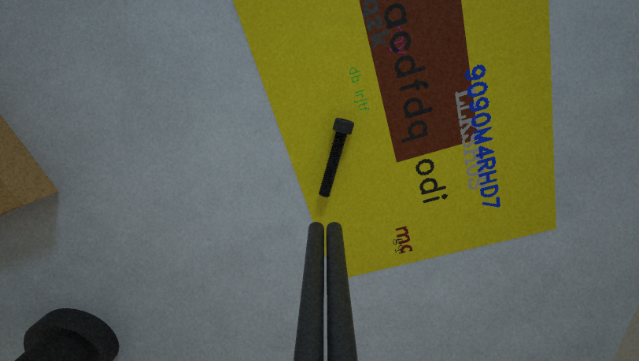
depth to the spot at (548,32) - 19.5cm
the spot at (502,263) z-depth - 26.1cm
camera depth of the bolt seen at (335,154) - 21.7cm
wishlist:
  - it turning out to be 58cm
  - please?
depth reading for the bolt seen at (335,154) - 21.7cm
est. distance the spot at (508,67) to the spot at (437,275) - 19.1cm
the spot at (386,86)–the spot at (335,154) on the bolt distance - 6.5cm
